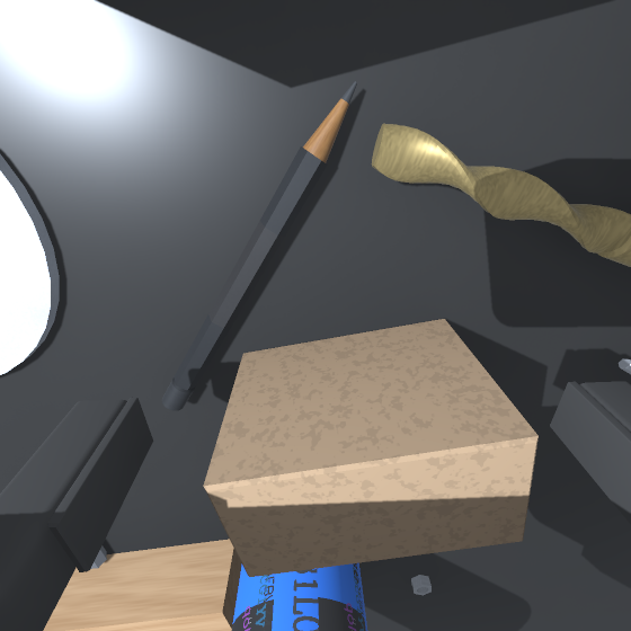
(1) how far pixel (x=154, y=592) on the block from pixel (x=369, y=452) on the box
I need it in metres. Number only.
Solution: 0.151
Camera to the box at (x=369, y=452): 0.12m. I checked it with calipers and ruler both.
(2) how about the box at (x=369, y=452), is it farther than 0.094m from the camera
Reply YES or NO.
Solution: YES.
